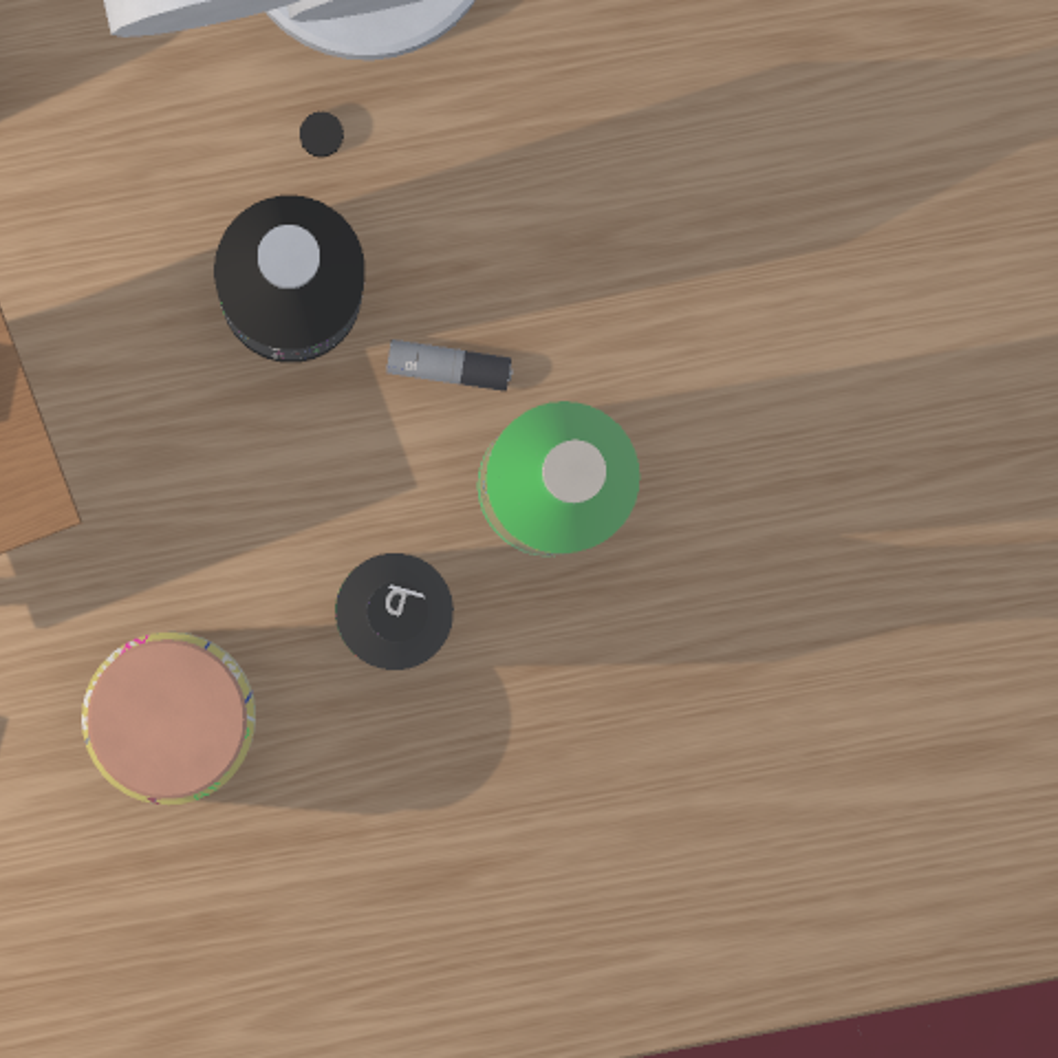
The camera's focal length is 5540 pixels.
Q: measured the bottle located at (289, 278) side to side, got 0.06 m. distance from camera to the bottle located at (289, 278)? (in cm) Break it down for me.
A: Real size = 6.0 cm (given)
Endpoints: (214, 279), (364, 279)
Size in the image = 364 - 214 = 150 px
Depth = focal length × real size / size in the image = 5540 × 6.0 / 150 = 221.6 cm
